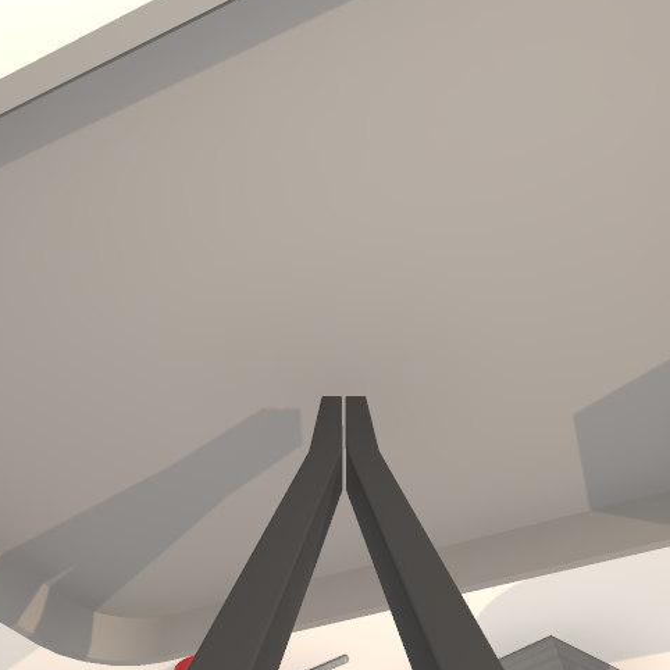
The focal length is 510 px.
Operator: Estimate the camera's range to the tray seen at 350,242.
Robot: 10.3 centimetres
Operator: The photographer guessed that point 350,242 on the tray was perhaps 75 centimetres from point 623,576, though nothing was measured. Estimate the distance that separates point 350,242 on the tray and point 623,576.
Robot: 16.9 centimetres
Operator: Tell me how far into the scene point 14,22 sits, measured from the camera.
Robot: 8.3 centimetres
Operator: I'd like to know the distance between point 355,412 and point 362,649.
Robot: 15.7 centimetres
